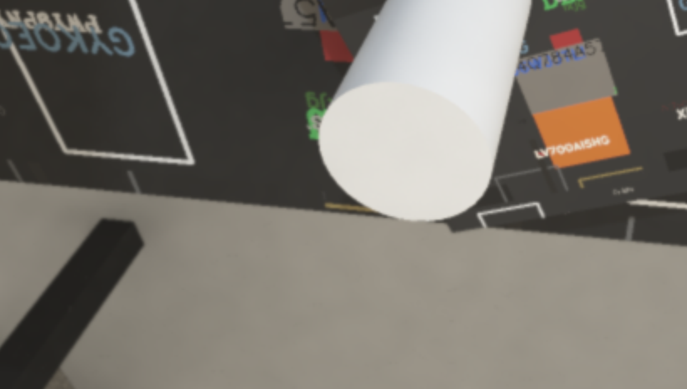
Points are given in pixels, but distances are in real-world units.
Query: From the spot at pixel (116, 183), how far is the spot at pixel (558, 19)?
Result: 238 millimeters
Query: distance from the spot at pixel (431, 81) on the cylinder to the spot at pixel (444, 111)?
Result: 8 millimeters
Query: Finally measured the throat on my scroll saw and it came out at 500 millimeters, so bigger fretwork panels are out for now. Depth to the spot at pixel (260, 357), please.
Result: 1861 millimeters
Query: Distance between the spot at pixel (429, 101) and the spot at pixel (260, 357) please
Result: 1752 millimeters
